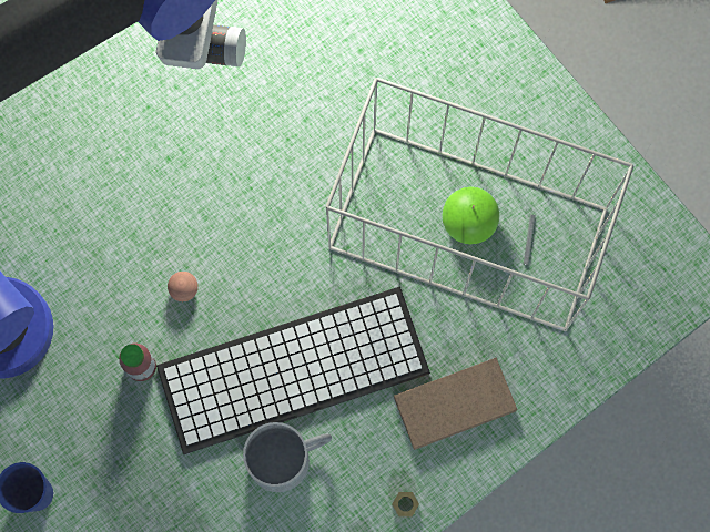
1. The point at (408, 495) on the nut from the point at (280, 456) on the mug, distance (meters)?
about 0.18m
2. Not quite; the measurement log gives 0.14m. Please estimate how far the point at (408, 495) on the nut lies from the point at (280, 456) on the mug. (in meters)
0.14m
